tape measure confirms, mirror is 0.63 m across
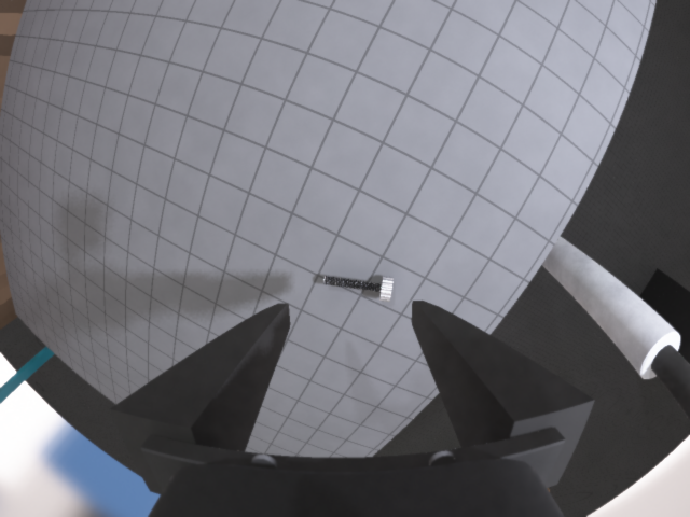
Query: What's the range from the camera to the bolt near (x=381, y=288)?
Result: 0.289 m from the camera.
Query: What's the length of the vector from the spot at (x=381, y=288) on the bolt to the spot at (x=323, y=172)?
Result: It's about 0.118 m.
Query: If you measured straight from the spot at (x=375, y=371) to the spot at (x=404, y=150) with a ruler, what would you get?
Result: 0.246 m
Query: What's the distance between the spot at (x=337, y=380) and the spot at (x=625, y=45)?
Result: It comes to 0.512 m.
